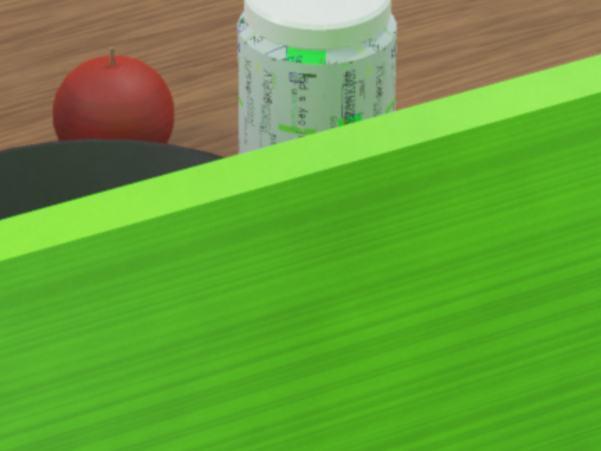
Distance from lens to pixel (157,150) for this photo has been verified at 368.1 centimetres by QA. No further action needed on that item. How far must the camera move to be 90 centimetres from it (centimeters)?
278.1 centimetres
